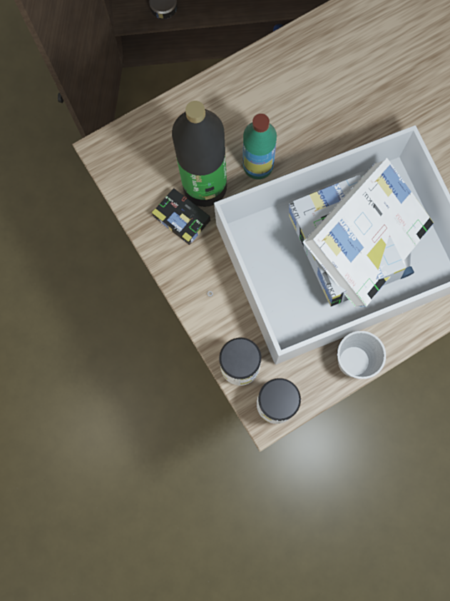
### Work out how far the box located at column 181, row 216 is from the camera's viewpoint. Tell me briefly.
I'd estimate 1345 mm.

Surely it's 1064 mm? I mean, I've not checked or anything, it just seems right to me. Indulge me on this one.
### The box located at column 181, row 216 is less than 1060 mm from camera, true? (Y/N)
N

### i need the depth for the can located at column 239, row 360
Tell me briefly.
About 1197 mm.

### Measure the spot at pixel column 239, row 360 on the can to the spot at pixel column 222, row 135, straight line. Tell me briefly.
381 mm

